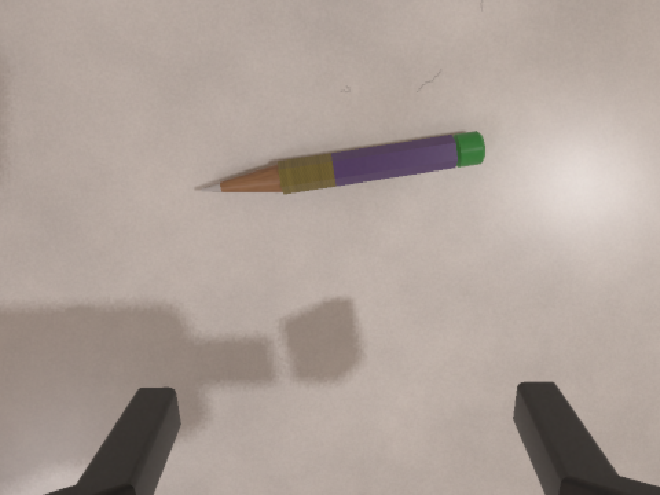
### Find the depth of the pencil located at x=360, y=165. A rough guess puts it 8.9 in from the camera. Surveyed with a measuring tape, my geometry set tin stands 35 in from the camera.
Depth: 6.6 in.

